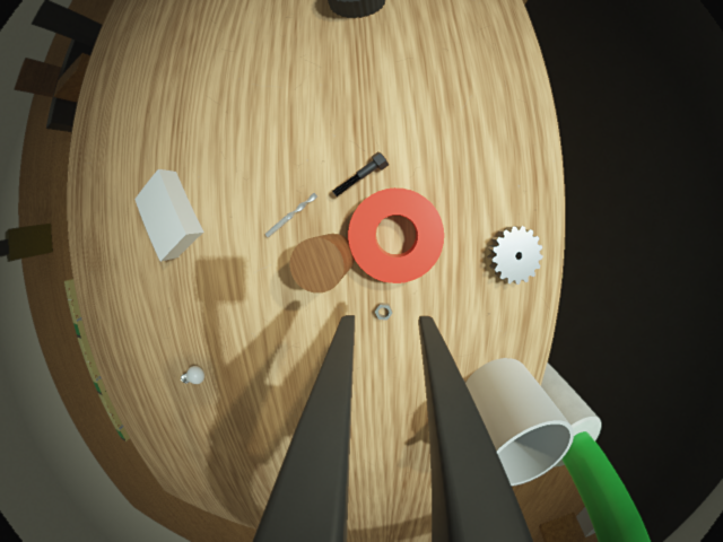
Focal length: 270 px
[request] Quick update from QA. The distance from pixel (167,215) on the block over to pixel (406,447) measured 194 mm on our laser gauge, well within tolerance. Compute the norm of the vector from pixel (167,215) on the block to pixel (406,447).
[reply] 194 mm.
